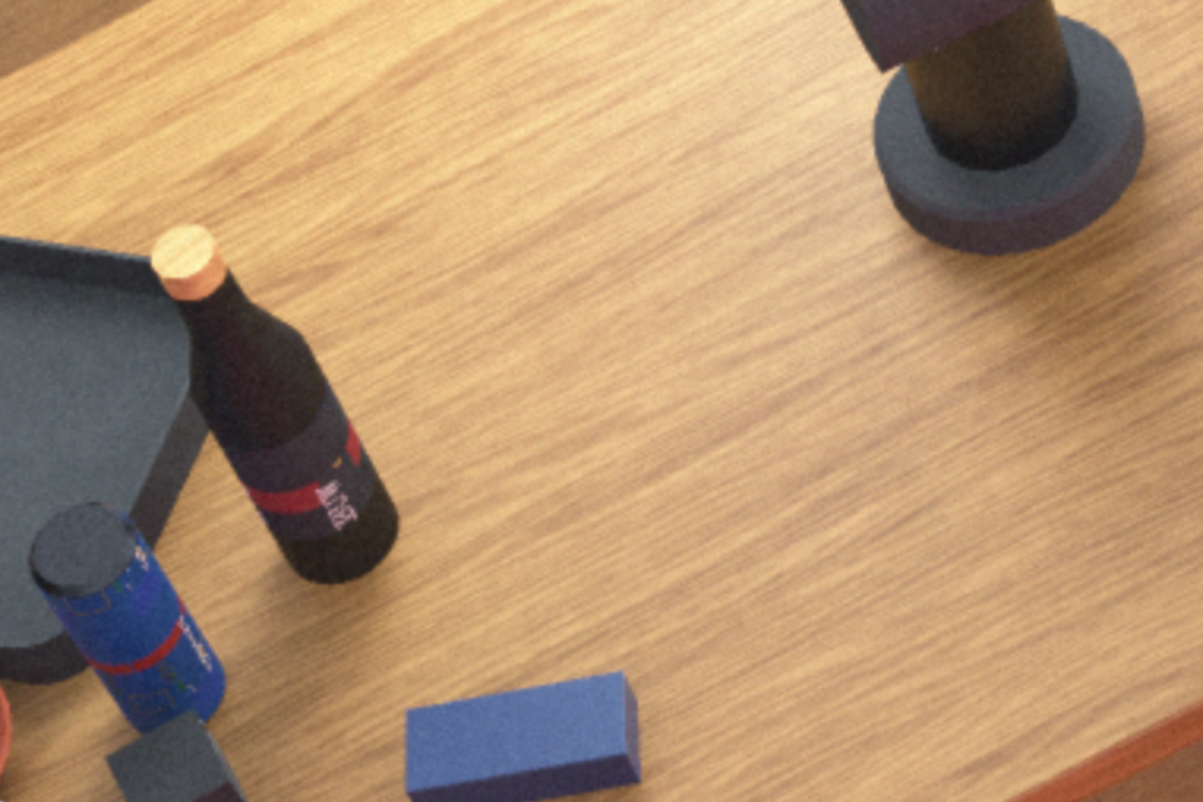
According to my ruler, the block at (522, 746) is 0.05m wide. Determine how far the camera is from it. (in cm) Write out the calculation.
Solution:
Actual size ≈ 5.0 cm (as stated)
Edges: (512, 693), (531, 799)
Size in pixels = √((531 - 512)² + (799 - 693)²) = 108 px
Focal length ≈ 4610 px
Depth = focal length · actual size / size in pixels = 4610 · 5.0 / 108 = 213.4 cm
